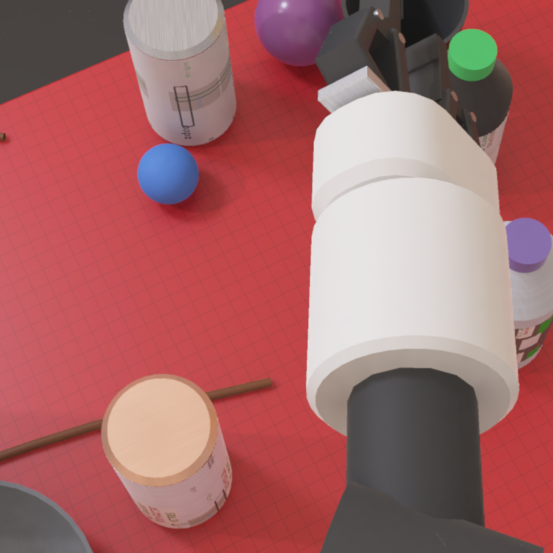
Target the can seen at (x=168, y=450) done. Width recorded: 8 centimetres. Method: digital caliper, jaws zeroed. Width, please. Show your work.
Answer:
Real size ~ 8.0 cm (from the question)
So the width is 8.0 cm.
